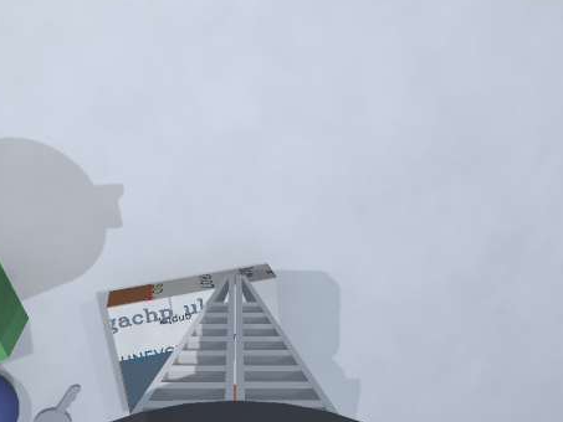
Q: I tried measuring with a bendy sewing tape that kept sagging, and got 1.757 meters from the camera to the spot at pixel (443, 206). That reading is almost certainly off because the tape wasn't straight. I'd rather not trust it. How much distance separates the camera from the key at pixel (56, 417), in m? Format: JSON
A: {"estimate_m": 0.295}
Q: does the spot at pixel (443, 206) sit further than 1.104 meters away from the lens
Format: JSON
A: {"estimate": false}
